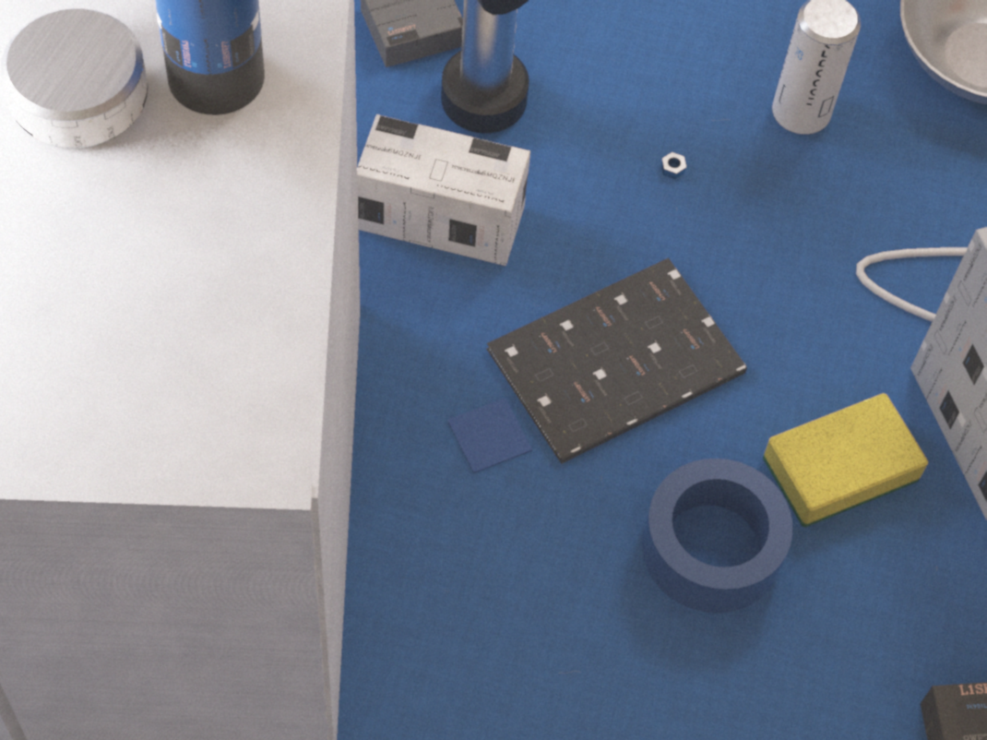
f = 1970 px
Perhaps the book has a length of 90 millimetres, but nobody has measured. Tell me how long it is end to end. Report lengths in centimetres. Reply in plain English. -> The true length of the book, not its pixel size, is 18.3cm.
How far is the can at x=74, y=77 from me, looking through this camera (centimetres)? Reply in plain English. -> The can at x=74, y=77 is at a depth of 117cm.
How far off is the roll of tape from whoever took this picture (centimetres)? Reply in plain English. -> Seen from the camera, the roll of tape lies at a depth of 157.1cm.
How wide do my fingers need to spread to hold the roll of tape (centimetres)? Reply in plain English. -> The roll of tape measures 11cm across.
